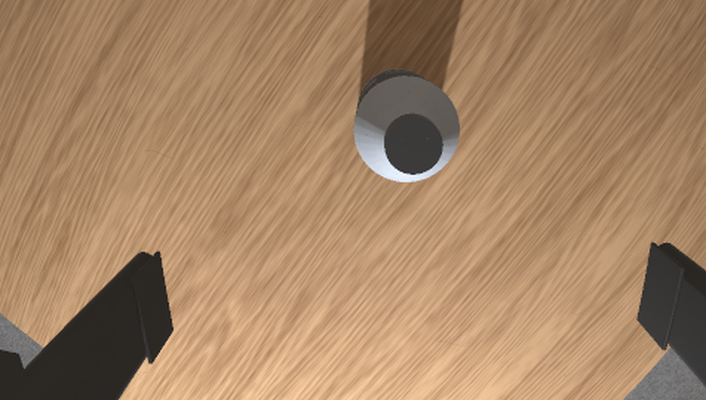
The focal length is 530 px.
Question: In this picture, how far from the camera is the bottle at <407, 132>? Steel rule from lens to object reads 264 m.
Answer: 264 m can't be right. It looks like about 264mm.

